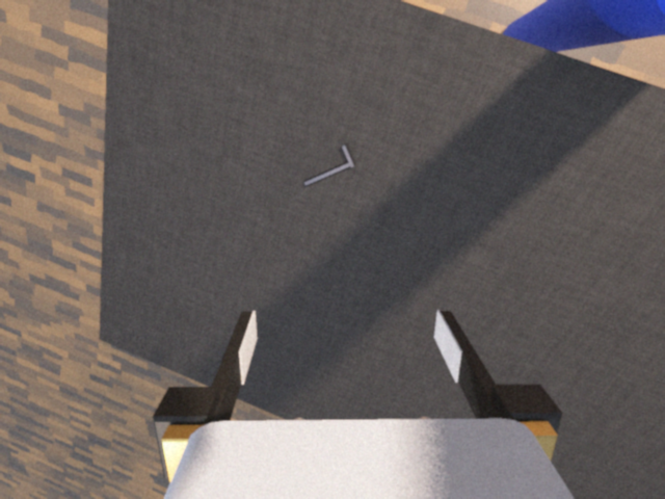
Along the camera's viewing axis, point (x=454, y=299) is 48.5 centimetres out.
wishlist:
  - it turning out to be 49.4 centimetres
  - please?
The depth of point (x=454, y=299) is 48.5 centimetres.
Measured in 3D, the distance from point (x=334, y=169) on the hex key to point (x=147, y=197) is 26.5 centimetres.
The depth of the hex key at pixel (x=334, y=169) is 44.7 centimetres.
